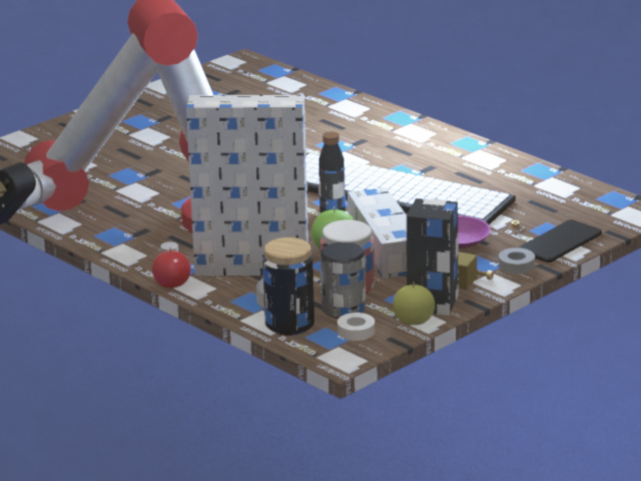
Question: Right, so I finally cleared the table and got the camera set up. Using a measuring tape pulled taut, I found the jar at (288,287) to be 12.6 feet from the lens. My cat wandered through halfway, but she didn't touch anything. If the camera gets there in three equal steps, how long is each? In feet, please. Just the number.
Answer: 4.2

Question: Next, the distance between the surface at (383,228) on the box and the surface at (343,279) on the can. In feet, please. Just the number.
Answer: 0.7

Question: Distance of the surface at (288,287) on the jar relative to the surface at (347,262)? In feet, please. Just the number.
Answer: 0.4

